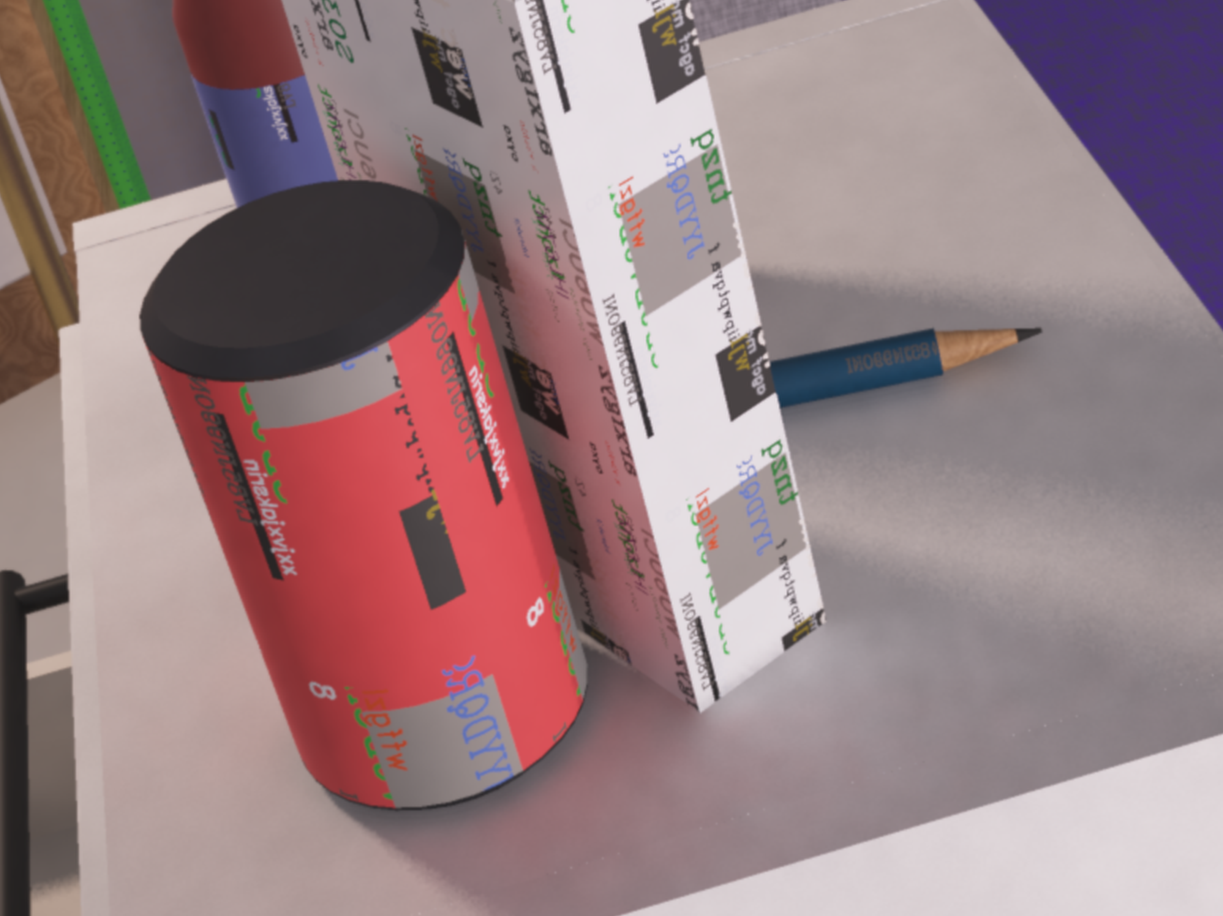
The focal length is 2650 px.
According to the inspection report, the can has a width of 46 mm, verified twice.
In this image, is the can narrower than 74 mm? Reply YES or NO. YES.
